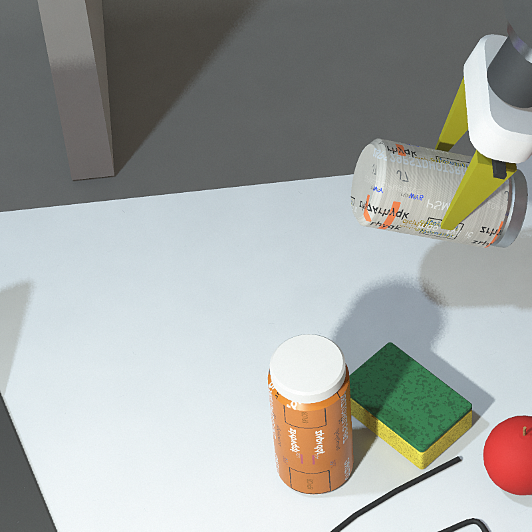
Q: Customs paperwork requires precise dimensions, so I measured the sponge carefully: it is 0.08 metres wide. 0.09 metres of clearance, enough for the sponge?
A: yes
